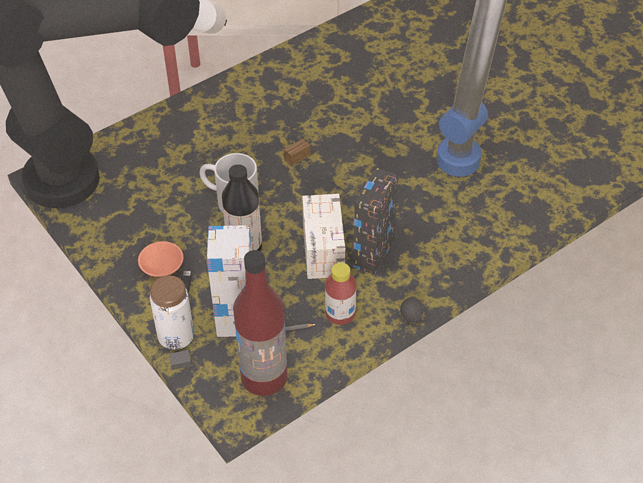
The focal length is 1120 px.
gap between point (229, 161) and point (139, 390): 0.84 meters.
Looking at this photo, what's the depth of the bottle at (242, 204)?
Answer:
That's 2.16 meters.
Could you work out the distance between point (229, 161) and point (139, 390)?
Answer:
Straight line: 0.84 meters.
